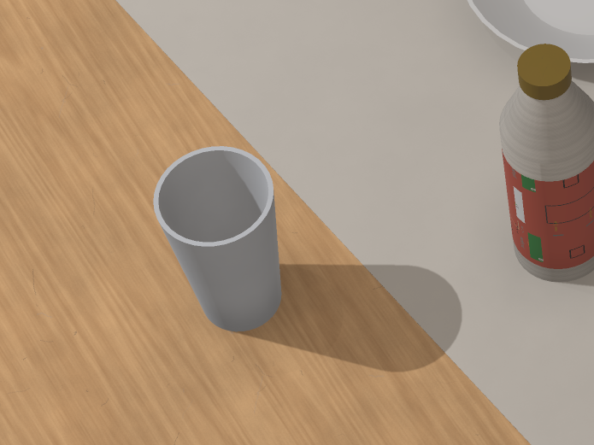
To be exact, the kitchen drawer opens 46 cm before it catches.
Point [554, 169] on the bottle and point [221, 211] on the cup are 22 cm apart.
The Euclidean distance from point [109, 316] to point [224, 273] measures 12 cm.
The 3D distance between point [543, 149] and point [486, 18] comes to 22 cm.
